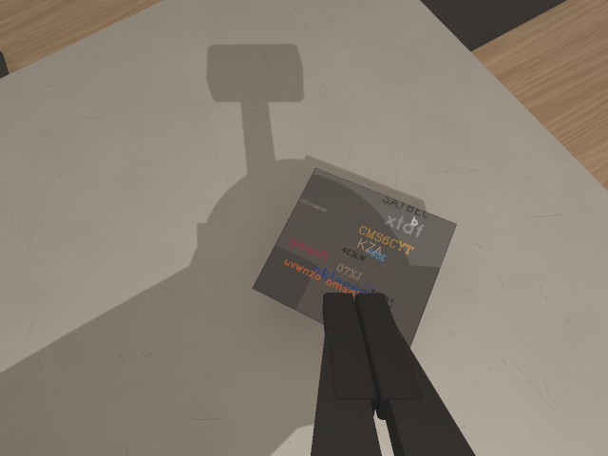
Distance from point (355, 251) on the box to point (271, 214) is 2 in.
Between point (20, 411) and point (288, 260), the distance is 5.2 in.
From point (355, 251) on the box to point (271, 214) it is 2 in.
